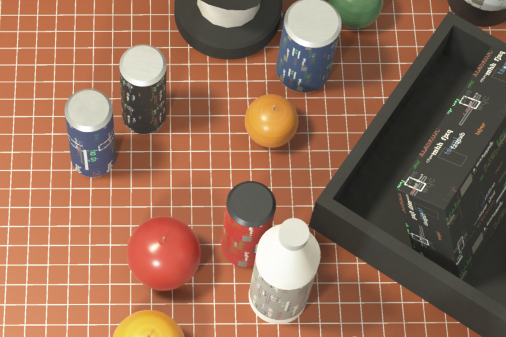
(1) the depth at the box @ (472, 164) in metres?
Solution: 1.4 metres
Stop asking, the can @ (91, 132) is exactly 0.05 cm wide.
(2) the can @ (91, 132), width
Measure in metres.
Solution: Roughly 0.05 metres. The 0.05 cm figure must have the wrong number or unit.
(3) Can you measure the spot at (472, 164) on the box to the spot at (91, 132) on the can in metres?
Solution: 0.41 metres
